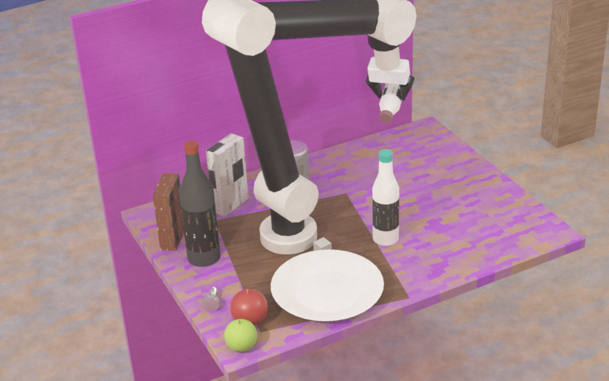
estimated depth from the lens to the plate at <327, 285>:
2.4 metres
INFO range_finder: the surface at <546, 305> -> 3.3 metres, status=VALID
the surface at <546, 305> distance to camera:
3.3 metres
